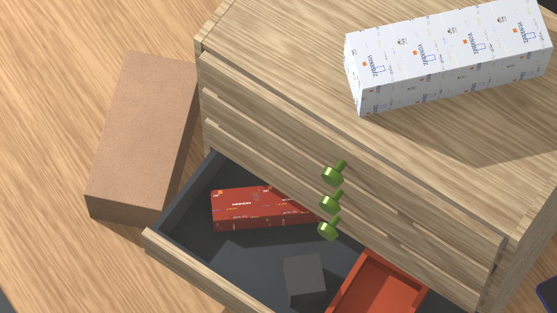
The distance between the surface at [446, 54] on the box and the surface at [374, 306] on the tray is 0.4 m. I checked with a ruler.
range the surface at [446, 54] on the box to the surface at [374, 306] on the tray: 0.4 m.
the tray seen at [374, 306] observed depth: 1.8 m.
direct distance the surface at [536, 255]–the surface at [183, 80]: 0.5 m.
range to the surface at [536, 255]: 1.9 m.
